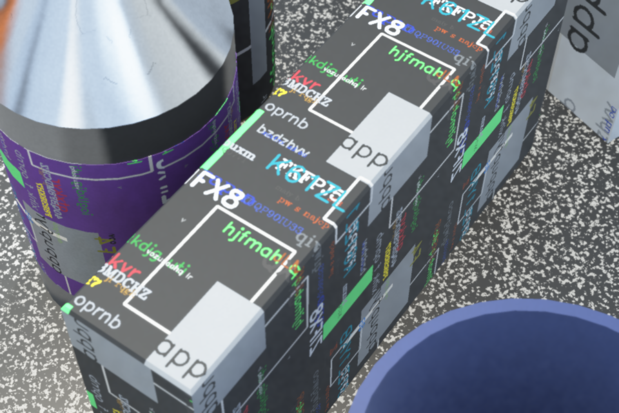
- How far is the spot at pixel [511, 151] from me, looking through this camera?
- 36.8 cm
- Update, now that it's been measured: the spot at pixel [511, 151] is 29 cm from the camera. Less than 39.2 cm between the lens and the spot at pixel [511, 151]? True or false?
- true
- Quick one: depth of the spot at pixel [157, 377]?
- 18.9 cm
